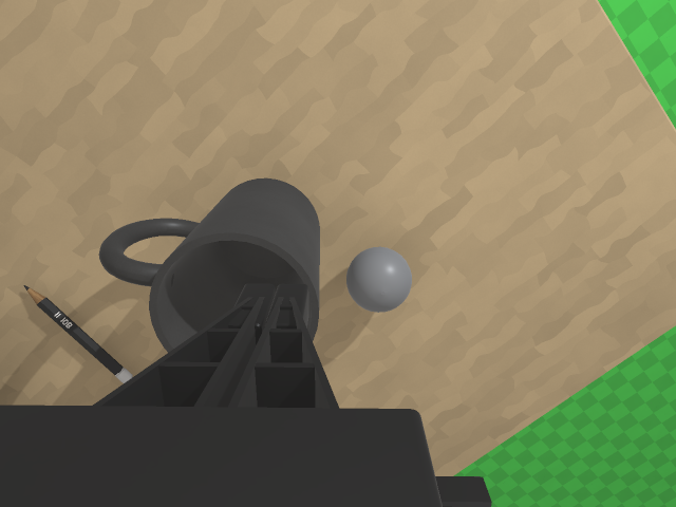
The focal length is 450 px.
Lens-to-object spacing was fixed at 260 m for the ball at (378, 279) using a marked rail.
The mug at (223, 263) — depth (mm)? around 276 mm
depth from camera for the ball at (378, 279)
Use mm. That 260 m doesn't fit this picture. I'd estimate 257 mm.
